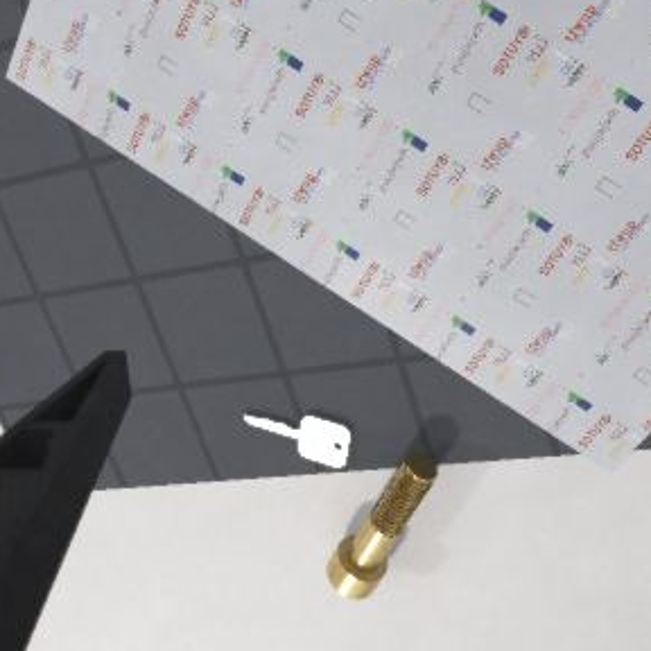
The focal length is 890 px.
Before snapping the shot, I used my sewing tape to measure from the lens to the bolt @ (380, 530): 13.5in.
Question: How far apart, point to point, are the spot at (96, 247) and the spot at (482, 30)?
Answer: 6.8in

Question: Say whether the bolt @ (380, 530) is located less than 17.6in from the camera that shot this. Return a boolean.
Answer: true

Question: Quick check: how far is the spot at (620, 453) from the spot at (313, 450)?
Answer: 4.6in

